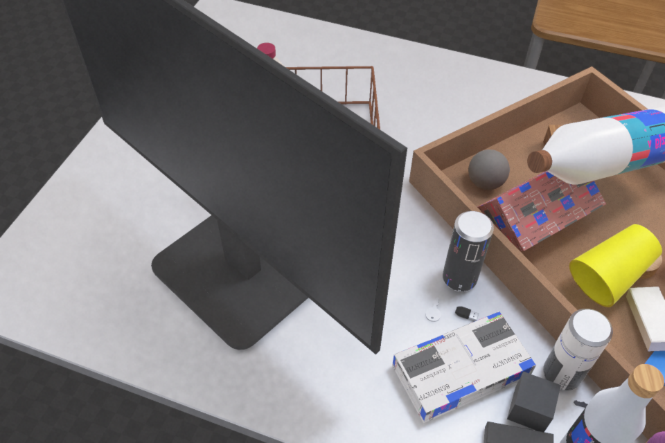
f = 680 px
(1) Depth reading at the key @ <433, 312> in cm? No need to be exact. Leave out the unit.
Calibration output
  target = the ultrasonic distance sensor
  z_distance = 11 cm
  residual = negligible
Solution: 100
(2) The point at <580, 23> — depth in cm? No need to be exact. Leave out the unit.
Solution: 187
